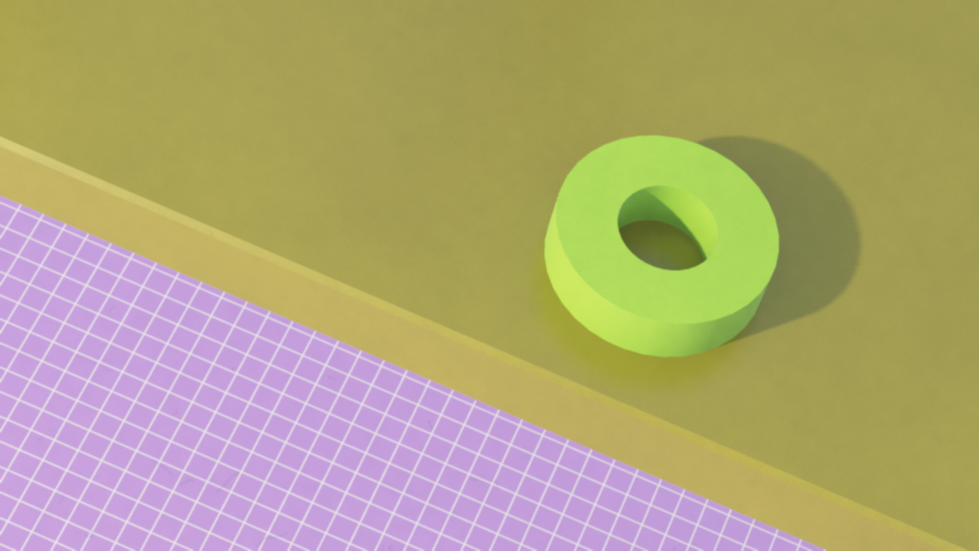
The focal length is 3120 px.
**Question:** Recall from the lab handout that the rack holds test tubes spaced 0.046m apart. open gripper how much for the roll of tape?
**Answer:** 0.07m

